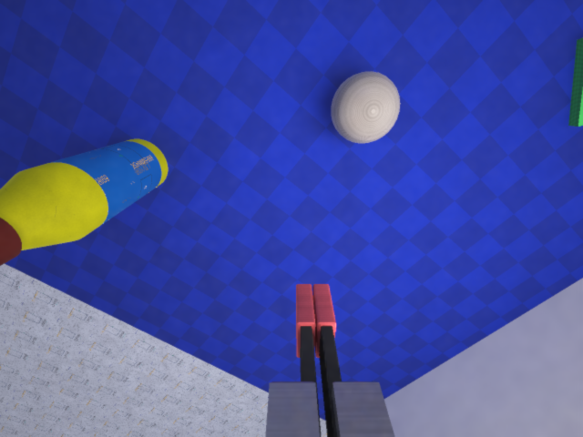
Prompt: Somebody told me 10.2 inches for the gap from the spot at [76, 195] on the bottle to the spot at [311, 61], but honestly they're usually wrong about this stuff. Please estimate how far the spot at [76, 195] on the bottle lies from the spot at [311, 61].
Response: around 8.3 inches

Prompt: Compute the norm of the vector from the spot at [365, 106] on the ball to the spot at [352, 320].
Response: around 11.4 inches

